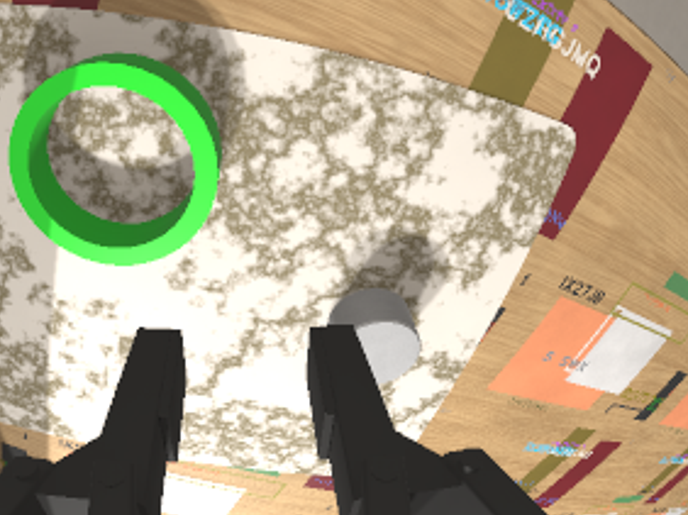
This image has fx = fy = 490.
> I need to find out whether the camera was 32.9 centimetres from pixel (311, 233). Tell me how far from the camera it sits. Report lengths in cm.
24.7
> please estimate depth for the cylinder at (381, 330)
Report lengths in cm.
25.1
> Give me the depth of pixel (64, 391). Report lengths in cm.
28.5
